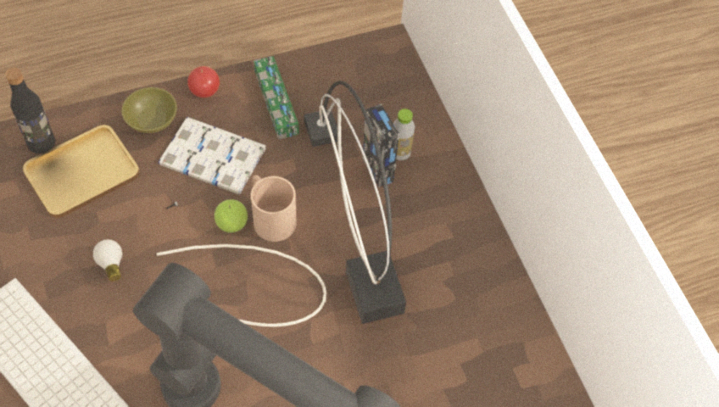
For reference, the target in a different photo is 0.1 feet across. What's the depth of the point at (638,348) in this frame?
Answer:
about 5.2 feet
